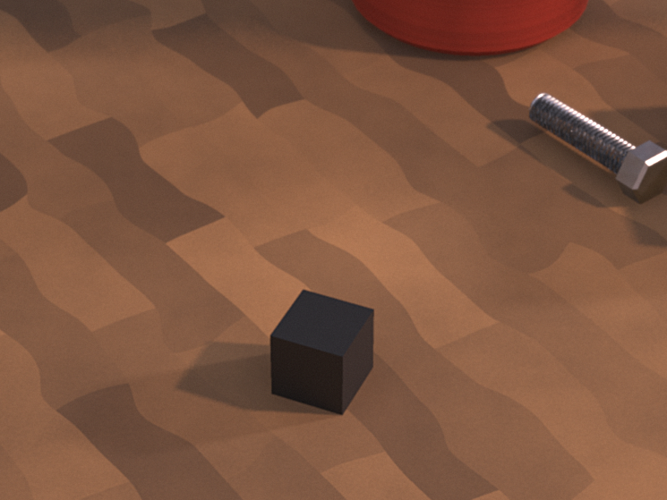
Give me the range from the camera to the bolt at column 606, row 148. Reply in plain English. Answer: It's roughly 57.7 cm from the lens.
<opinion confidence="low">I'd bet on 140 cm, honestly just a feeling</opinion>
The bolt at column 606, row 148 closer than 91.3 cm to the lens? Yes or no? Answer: Yes.
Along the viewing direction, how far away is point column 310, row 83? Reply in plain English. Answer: 62.4 cm, roughly.
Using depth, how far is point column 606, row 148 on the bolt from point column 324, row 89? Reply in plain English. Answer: Roughly 9.8 cm.
